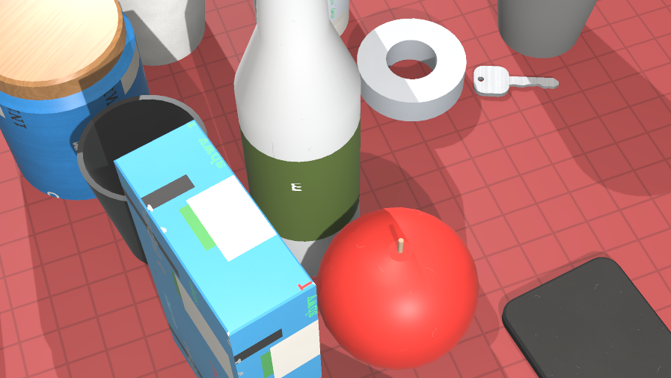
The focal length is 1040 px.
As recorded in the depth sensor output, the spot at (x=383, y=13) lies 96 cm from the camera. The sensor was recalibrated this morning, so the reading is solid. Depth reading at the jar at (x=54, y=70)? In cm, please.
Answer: 73.3 cm.
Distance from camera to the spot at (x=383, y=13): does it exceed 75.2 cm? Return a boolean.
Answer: True
